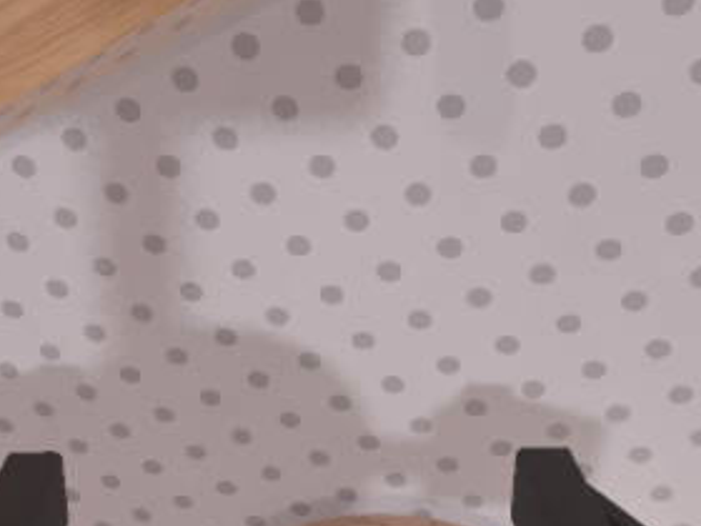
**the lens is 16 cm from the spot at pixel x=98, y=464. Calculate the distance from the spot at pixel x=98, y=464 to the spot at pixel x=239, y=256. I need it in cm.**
5.1 cm

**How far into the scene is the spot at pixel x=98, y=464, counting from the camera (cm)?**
16 cm

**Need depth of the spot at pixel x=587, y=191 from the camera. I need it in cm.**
12.2 cm

